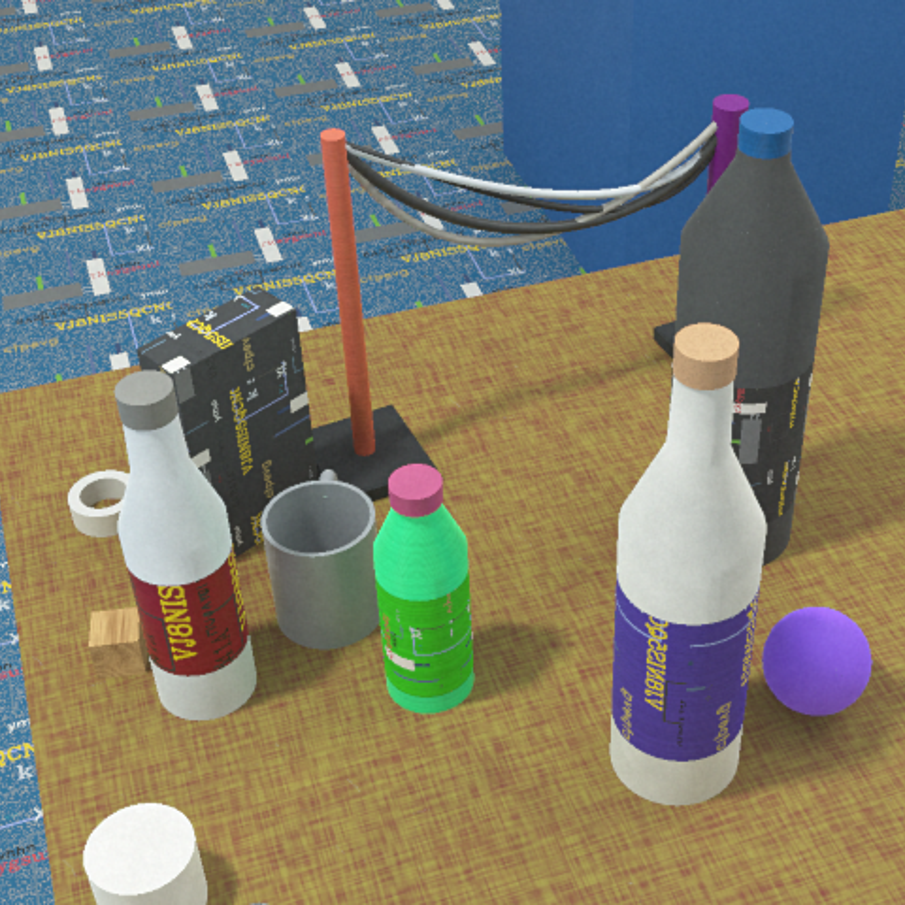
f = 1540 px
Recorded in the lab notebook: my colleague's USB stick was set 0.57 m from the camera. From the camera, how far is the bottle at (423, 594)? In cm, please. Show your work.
True size ≈ 5.2 cm
Edges: (378, 592), (468, 585)
Size in pixels = √((468 − 378)² + (592 − 585)²) = 90 px
Depth = focal length × true size / size in pixels = 1540 × 5.2 / 90 = 89.0 cm
